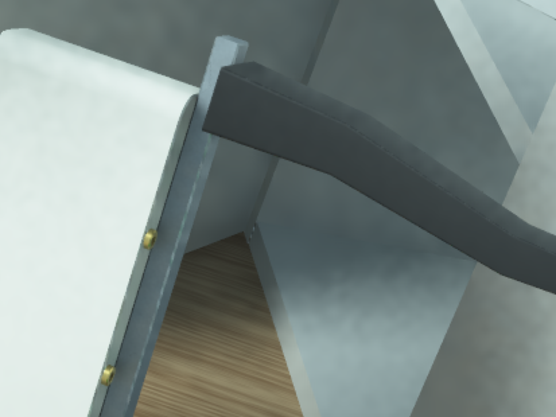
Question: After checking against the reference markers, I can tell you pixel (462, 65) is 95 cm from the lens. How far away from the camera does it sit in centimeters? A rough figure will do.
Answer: The answer is 95 cm.

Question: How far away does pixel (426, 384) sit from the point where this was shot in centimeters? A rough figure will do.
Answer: 74 cm.

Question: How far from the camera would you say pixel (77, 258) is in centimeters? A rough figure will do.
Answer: 53 cm.

